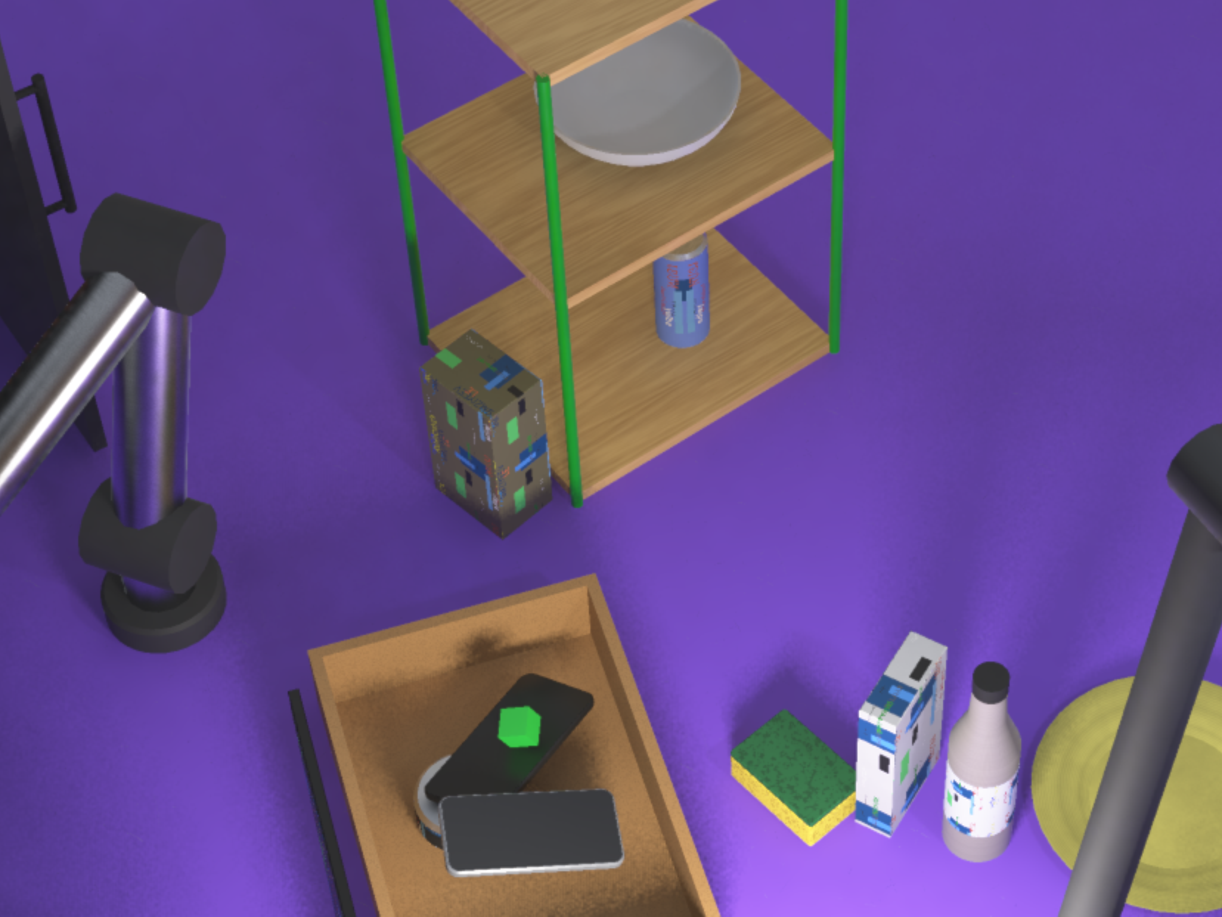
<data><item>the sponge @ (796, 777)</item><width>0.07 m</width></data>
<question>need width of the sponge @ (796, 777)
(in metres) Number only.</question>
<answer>0.07</answer>
